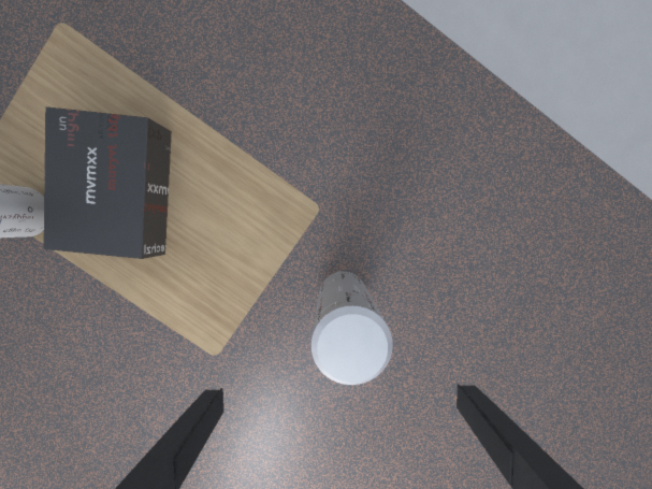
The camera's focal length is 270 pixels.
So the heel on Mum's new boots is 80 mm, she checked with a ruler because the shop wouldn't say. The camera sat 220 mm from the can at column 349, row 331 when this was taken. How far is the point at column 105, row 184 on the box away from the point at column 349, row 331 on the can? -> 347 mm
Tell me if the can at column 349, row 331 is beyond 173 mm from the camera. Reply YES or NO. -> YES
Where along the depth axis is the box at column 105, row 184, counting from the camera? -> 338 mm
